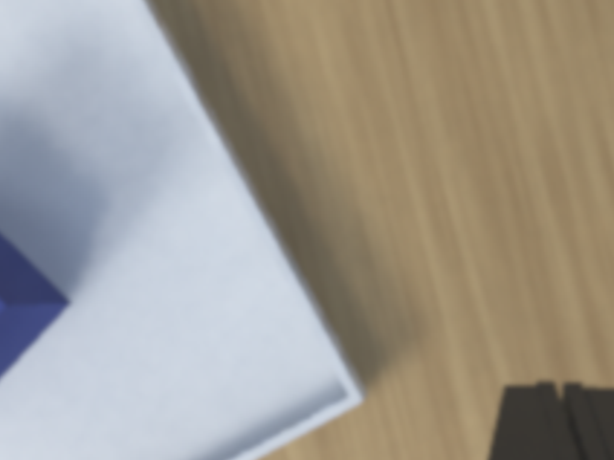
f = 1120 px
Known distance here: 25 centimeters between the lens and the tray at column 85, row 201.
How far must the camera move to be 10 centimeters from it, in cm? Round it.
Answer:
15
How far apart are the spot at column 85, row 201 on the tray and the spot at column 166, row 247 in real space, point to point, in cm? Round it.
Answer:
2
